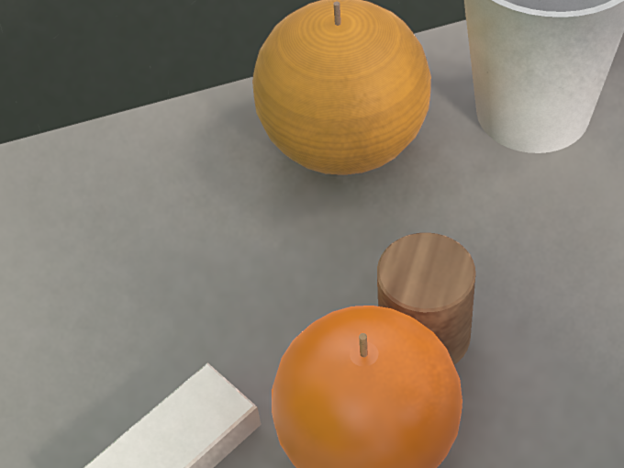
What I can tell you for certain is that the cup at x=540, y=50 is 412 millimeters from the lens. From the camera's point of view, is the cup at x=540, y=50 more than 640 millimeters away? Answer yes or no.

No.

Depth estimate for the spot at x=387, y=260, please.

385 millimeters.

